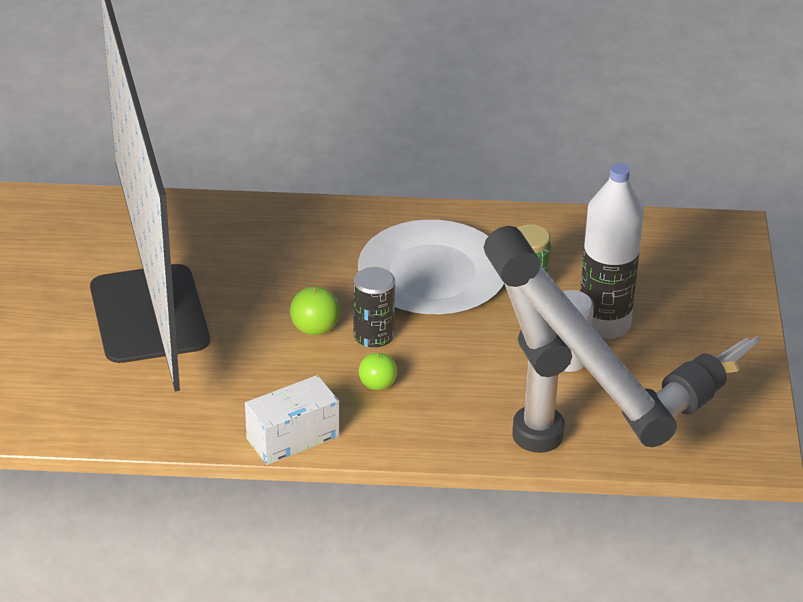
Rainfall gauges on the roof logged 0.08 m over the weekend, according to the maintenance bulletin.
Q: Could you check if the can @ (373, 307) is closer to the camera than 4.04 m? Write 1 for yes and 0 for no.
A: 1
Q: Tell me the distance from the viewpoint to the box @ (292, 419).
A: 3.13 m
